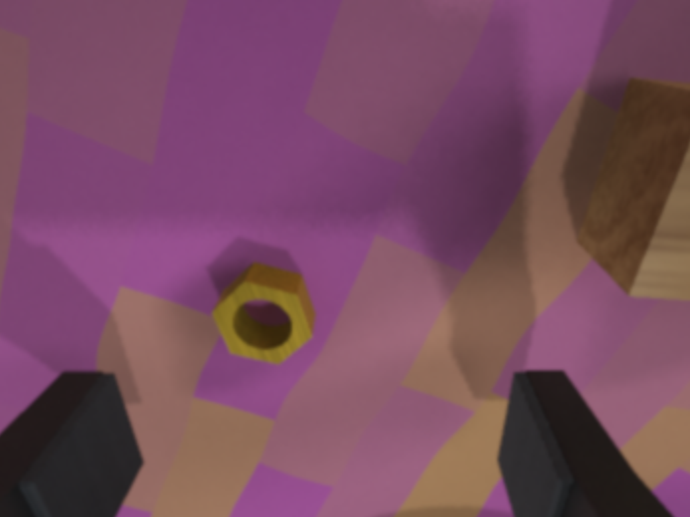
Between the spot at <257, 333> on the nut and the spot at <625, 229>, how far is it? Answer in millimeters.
In the real scene, the spot at <257, 333> on the nut and the spot at <625, 229> are separated by 67 mm, point to point.
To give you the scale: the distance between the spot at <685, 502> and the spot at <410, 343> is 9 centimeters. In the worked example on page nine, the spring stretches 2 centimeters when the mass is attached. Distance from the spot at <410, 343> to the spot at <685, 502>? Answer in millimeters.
The spot at <685, 502> and the spot at <410, 343> are 90 mm apart.
